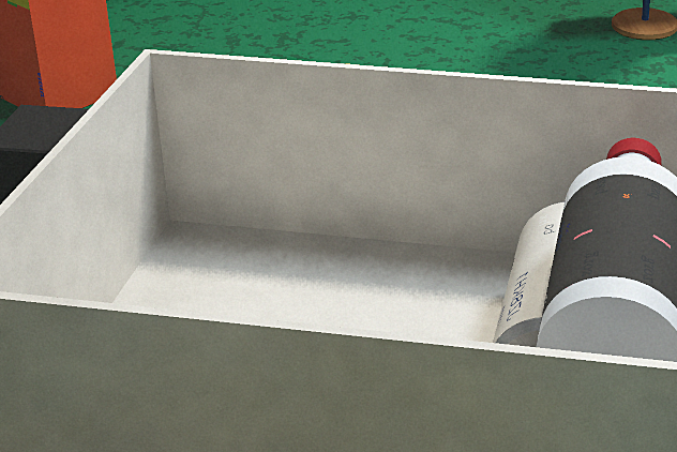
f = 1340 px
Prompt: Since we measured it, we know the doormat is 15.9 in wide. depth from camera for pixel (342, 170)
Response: About 32.4 in.

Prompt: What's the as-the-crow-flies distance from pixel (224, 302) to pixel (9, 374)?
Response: About 7.6 in.

